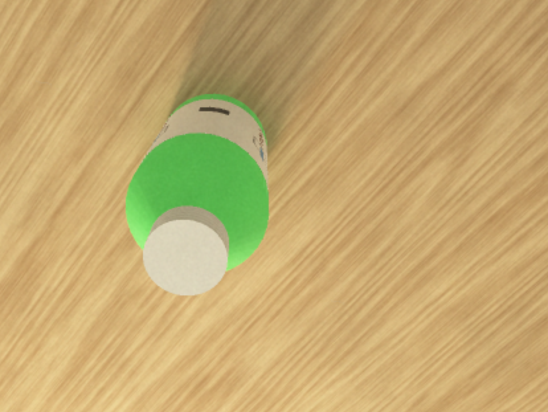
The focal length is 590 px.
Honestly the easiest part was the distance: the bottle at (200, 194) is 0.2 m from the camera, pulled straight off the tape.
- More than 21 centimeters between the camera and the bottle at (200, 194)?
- no
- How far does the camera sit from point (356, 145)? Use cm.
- 30.9 centimeters
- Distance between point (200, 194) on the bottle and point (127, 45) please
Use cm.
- 12.4 centimeters
